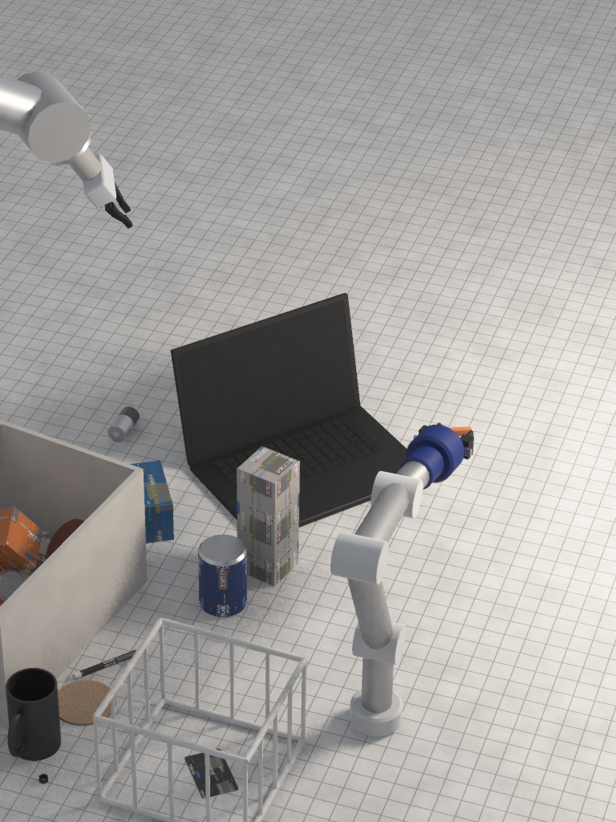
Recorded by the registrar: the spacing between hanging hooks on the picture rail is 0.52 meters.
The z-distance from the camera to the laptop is 3.8 meters.
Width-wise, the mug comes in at 0.07 meters.
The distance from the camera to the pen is 3.35 meters.
